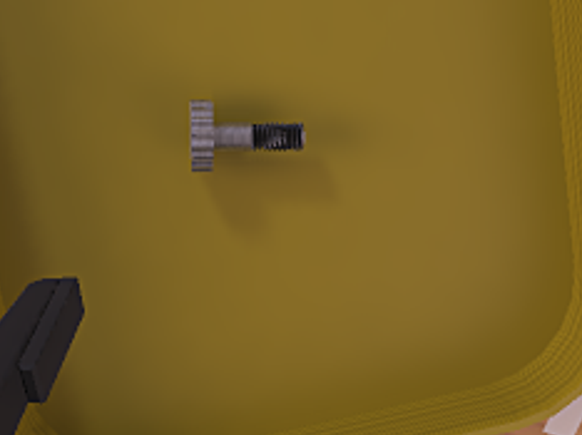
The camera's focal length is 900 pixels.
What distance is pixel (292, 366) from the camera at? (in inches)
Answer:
Pixel (292, 366) is at a depth of 10.4 inches.
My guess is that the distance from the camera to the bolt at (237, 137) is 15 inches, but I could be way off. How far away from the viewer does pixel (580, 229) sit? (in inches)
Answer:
The z-distance from the camera to pixel (580, 229) is 10.2 inches.
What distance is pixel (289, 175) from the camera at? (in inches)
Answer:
Pixel (289, 175) sits 9.9 inches from the camera.
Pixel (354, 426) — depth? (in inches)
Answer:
Pixel (354, 426) has a depth from the camera of 10.4 inches.
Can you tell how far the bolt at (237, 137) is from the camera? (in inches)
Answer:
The camera sees the bolt at (237, 137) at a depth of 9.2 inches.
